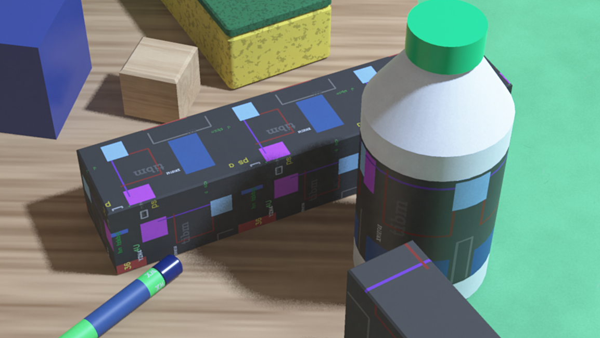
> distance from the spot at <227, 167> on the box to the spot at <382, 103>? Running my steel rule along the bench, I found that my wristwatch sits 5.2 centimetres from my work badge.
approx. 9 centimetres
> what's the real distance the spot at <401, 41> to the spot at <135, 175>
approx. 20 centimetres
